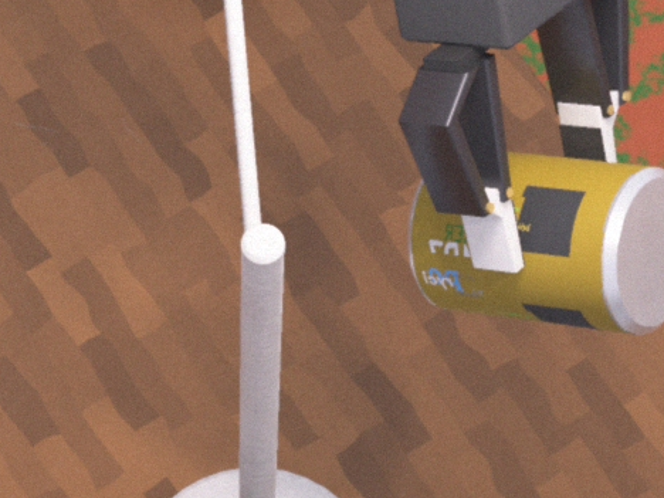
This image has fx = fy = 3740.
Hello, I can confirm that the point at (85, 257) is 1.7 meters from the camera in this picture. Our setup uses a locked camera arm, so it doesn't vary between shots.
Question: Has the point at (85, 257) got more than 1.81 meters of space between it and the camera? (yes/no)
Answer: No.

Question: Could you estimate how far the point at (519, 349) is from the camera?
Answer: 1.69 meters.

